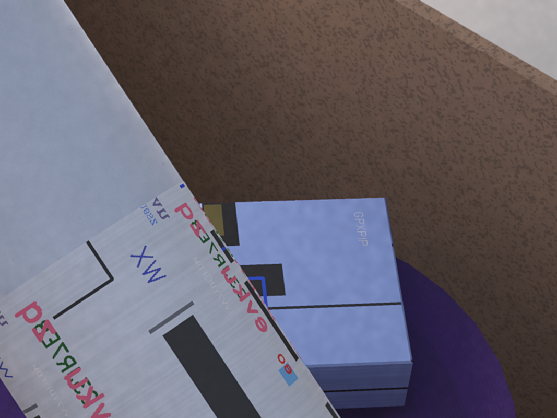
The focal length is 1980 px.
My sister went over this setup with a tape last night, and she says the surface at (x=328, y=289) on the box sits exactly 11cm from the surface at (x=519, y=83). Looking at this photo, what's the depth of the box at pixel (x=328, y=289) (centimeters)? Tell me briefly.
It's 76.9 cm away.

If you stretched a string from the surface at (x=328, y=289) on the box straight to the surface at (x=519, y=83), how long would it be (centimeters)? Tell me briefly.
That's given as 11 cm.

